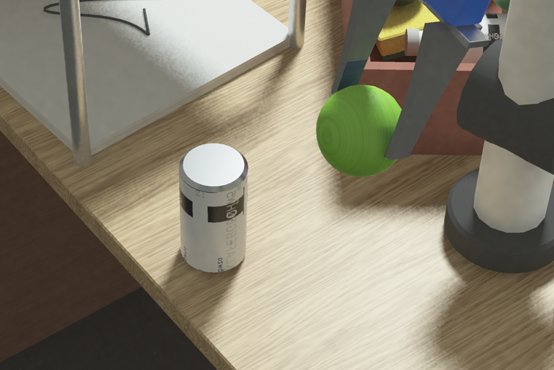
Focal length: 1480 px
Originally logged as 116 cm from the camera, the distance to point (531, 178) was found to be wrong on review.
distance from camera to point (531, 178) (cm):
142
